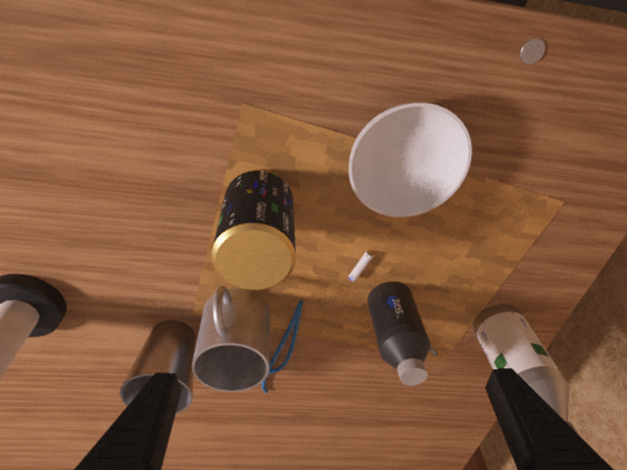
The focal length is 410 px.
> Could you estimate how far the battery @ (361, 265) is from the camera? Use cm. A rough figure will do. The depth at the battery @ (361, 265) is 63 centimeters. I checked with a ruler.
63 centimeters
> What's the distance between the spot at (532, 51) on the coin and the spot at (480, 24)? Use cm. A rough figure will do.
7 centimeters
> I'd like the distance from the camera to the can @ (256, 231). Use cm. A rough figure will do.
43 centimeters
